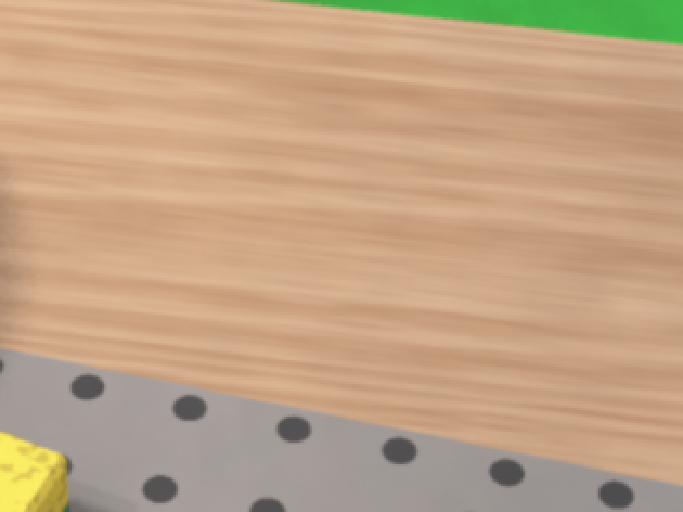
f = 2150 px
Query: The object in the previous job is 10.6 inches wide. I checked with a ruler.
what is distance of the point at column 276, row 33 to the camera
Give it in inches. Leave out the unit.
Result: 28.5
